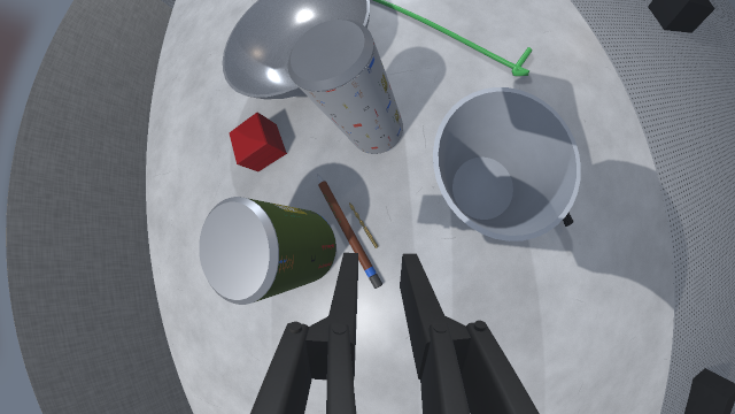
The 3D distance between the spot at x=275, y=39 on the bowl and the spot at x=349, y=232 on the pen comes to 265mm.
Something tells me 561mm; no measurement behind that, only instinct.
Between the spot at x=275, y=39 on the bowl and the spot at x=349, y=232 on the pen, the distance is 265mm.
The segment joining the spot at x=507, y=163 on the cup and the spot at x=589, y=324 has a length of 185mm.
